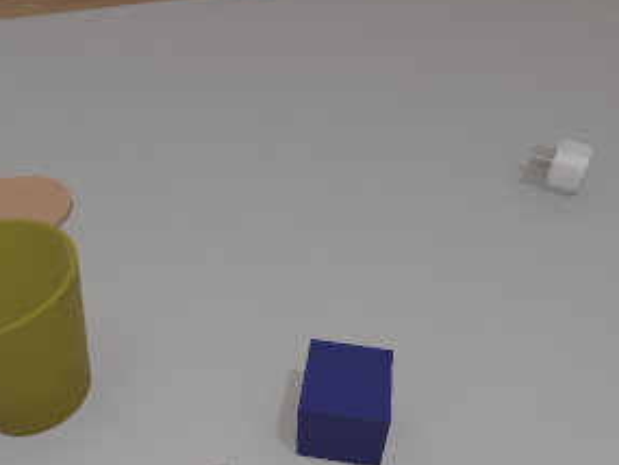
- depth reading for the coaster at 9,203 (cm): 42.3
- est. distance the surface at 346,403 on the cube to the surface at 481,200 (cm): 25.9
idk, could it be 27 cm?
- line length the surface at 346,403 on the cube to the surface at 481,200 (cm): 25.9
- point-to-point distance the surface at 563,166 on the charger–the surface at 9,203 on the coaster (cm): 43.6
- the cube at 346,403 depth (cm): 25.2
